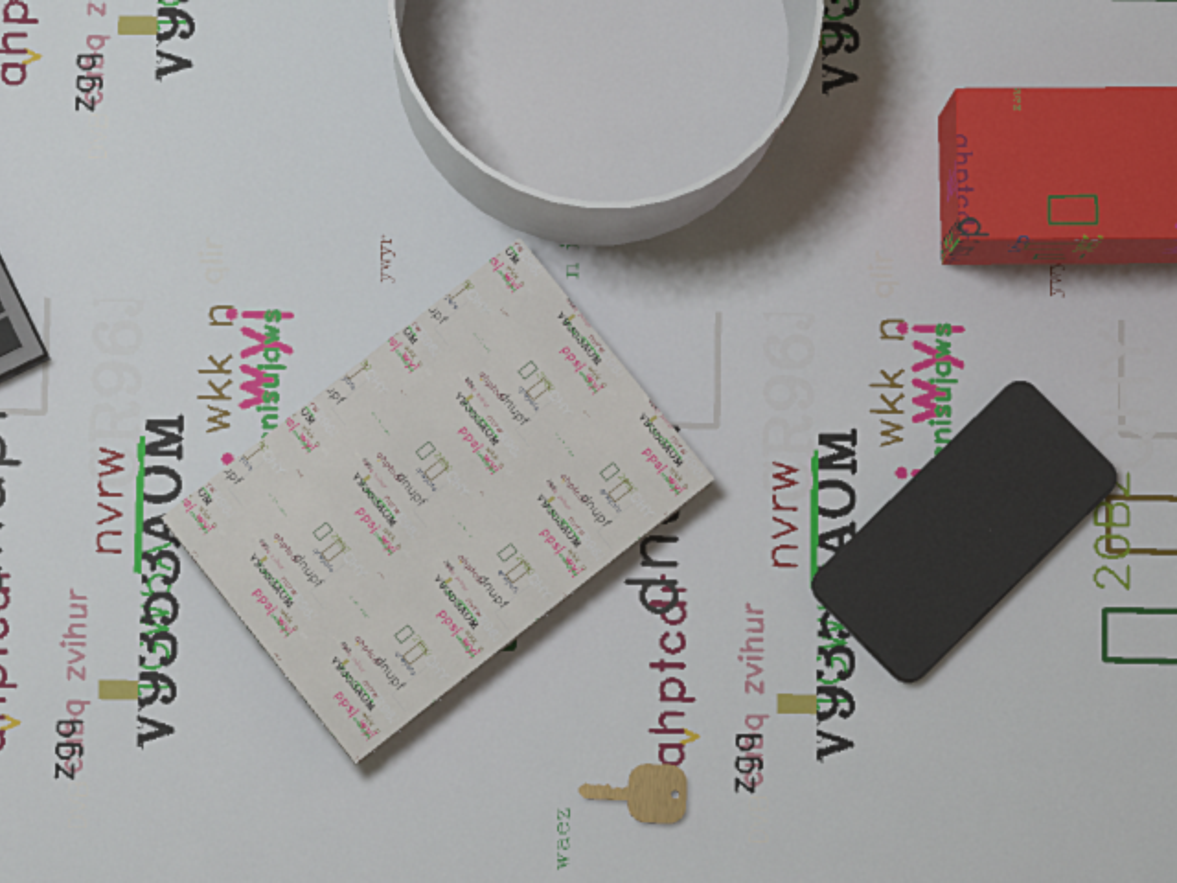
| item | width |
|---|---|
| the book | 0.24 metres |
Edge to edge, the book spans 0.24 metres.
